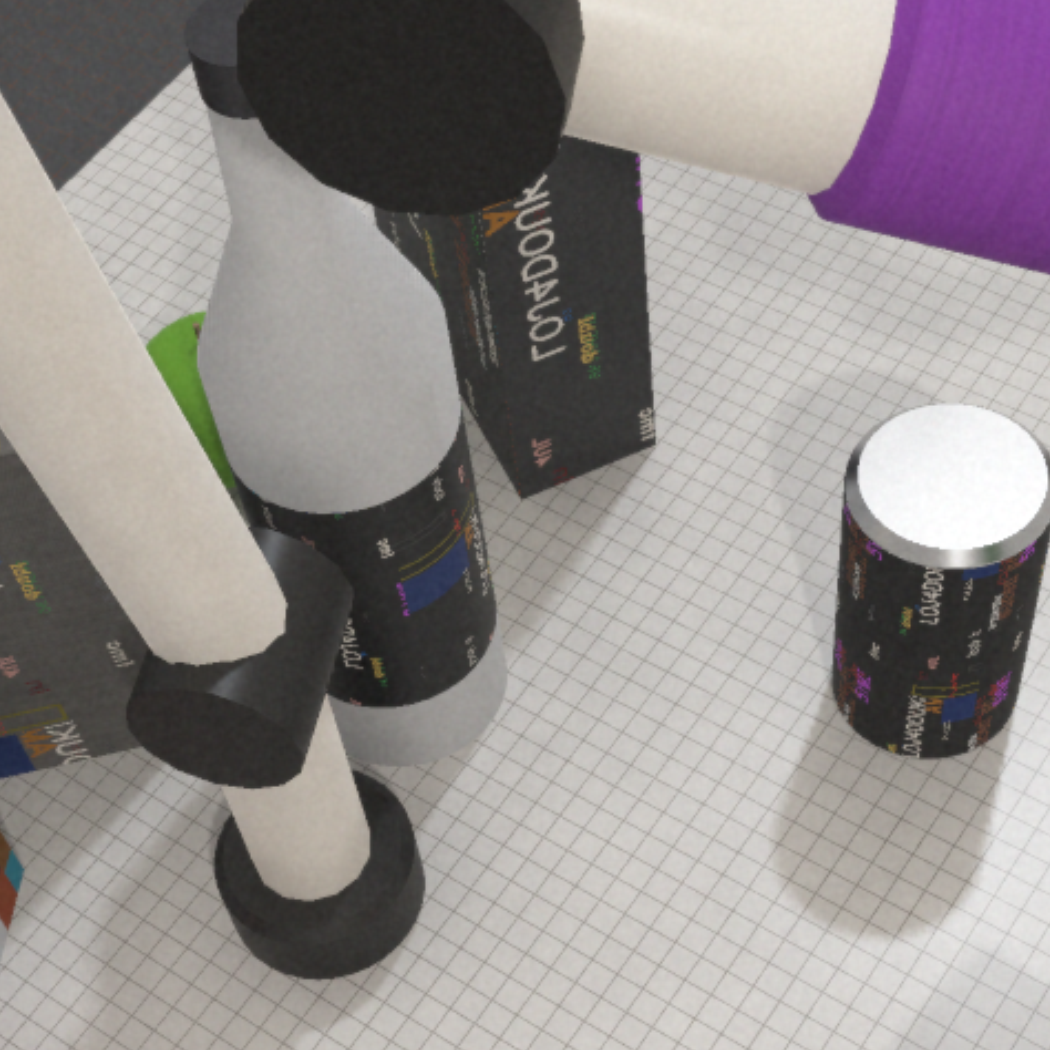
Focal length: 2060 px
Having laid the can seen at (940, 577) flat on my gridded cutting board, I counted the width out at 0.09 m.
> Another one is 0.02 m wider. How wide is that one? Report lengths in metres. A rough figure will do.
0.11
